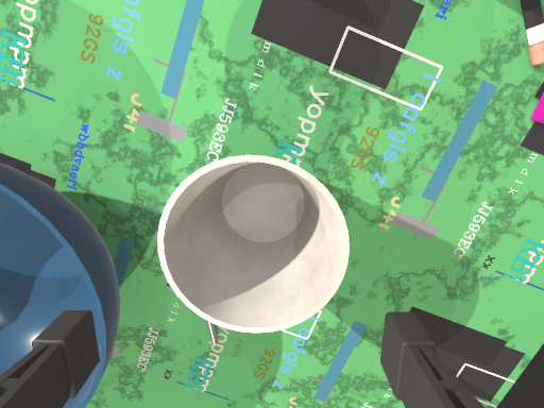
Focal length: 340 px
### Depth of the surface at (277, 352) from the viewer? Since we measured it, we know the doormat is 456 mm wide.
about 272 mm

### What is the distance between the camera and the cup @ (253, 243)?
about 238 mm

